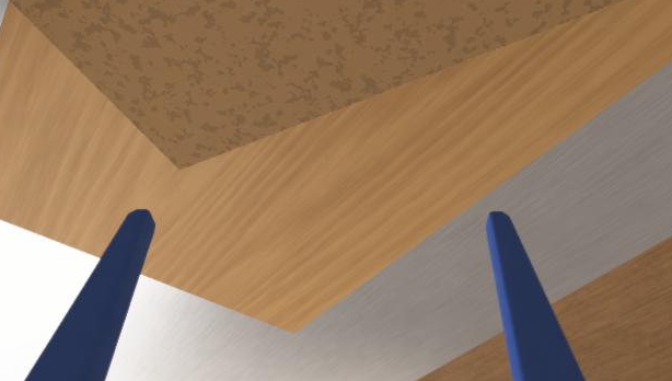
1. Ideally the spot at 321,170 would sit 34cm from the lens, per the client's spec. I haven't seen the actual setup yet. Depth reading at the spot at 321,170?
The camera is separated from the spot at 321,170 by 32.6cm.
